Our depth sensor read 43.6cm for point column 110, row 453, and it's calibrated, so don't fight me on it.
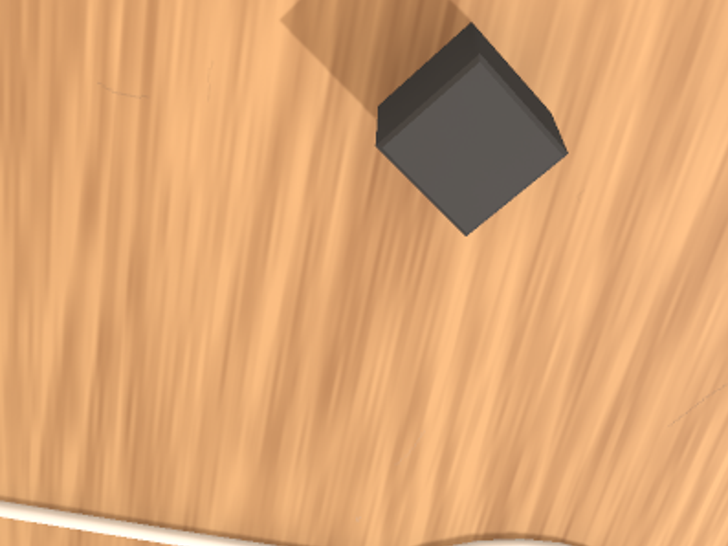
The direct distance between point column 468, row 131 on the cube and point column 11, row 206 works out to 18.6cm.
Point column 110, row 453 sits 43.6cm from the camera.
